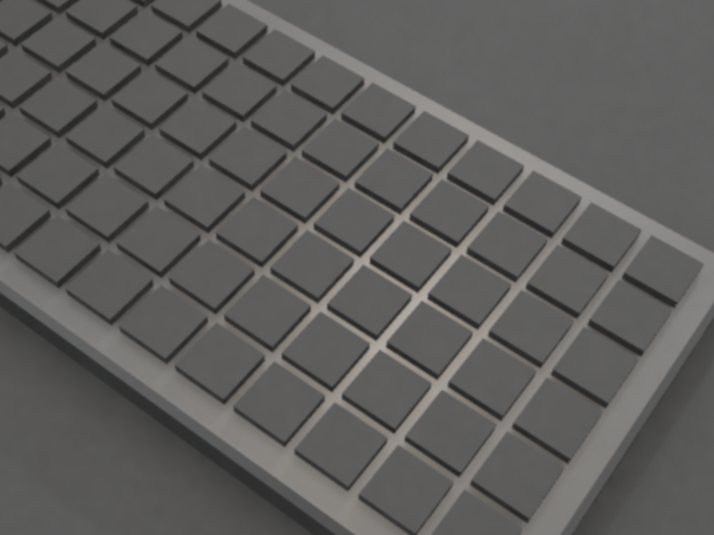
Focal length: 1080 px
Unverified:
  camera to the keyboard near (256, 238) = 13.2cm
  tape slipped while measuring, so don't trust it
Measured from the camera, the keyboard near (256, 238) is 29.4cm away.
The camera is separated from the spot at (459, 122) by 32.6cm.
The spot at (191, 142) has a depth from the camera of 31.3cm.
